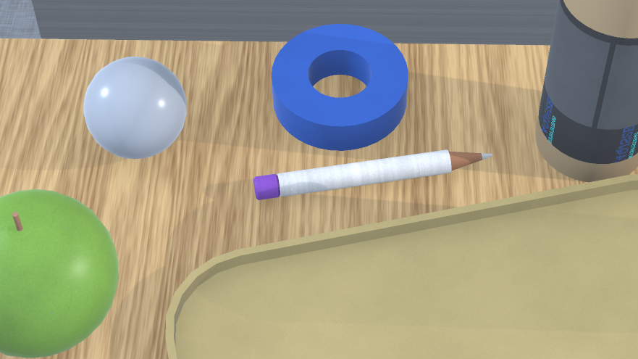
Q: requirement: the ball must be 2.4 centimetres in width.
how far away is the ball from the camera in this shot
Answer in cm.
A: 61.4 centimetres
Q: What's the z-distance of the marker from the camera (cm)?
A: 62.9 centimetres
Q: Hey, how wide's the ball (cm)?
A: 4.8 centimetres
